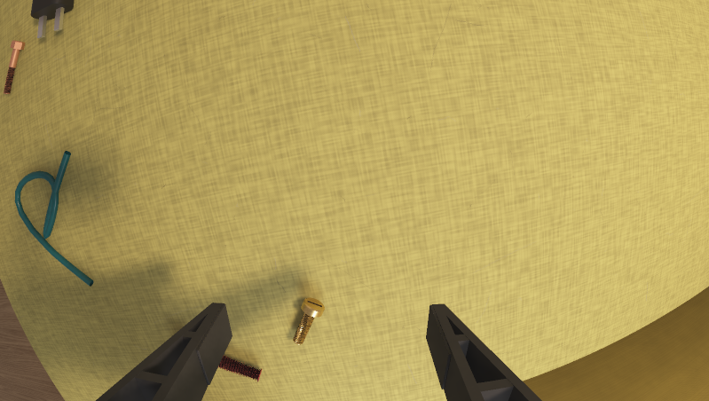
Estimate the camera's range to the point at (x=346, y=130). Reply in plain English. Approximately 7.9 inches.
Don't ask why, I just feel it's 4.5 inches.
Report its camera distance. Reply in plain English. Roughly 7.9 inches.
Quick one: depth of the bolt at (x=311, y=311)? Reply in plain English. Roughly 8.3 inches from the viewpoint.
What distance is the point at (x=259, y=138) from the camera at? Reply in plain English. It's 7.9 inches away.
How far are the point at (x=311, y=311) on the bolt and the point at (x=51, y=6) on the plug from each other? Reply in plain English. About 11.7 inches apart.
